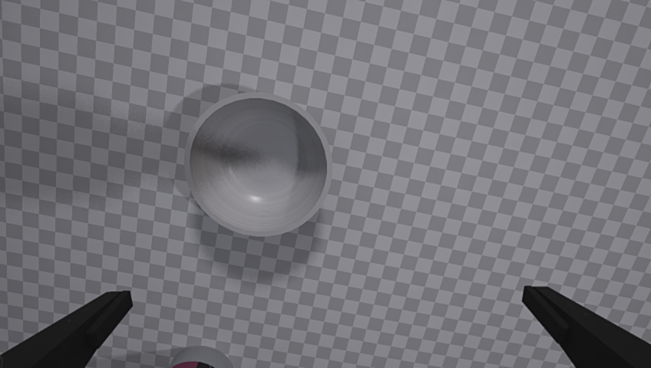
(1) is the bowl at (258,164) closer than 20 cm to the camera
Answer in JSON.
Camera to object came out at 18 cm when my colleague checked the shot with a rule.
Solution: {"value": true}
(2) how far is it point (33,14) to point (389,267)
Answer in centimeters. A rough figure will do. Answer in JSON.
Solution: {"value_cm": 21}
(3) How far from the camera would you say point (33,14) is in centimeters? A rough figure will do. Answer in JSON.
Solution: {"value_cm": 16}
